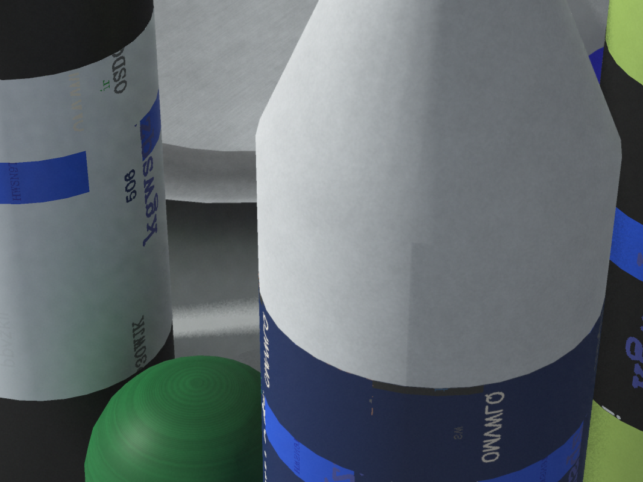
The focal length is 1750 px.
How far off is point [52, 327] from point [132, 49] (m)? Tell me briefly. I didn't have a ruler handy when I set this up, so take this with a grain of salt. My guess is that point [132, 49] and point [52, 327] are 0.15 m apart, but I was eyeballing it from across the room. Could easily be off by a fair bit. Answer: They're about 0.087 m apart.
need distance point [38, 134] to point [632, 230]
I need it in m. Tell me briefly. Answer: roughly 0.163 m
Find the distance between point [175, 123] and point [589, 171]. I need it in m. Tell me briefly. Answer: About 0.388 m.
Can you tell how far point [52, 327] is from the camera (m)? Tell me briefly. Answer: That's 0.503 m.
